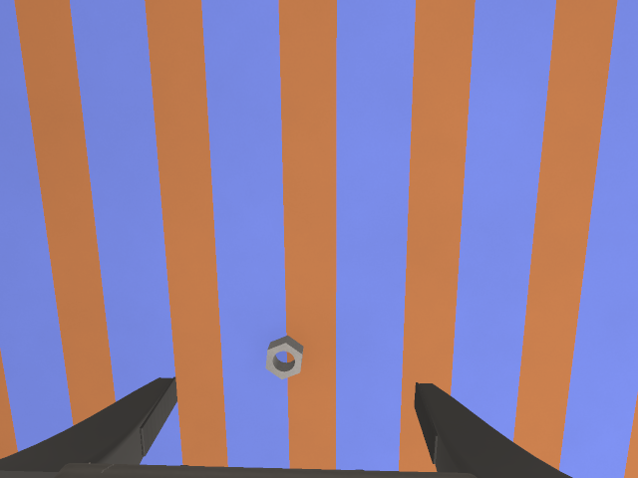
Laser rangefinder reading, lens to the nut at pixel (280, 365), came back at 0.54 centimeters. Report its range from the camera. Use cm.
That 0.54 centimeters doesn't fit this picture. I'd estimate 19.9 centimeters.
